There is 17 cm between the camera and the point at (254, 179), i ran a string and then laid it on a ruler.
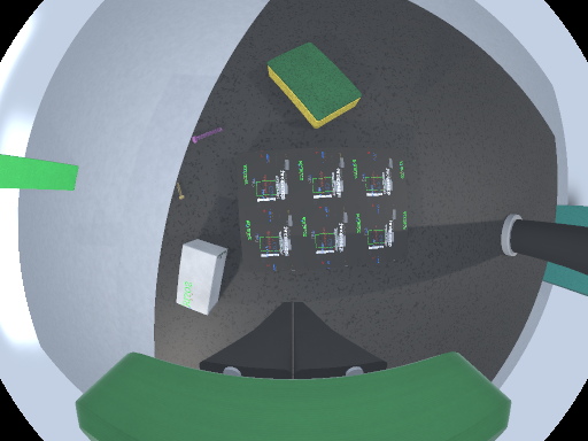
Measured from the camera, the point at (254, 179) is 17 cm away.
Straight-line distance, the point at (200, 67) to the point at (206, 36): 27.1 cm.
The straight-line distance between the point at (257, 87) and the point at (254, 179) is 10.9 cm.
